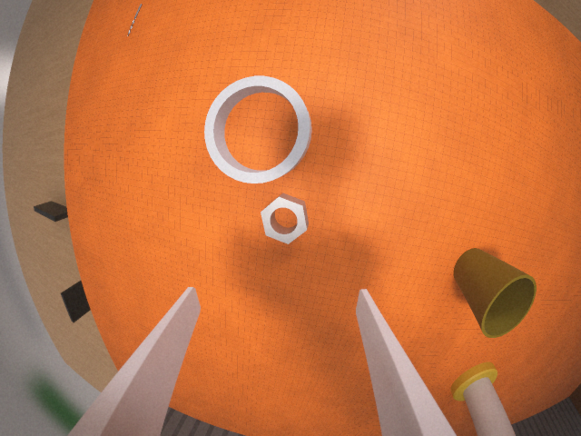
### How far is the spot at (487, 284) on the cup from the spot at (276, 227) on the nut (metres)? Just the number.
0.202

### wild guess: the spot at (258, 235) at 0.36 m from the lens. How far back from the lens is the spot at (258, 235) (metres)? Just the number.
0.24

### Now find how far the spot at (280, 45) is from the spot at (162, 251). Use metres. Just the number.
0.271

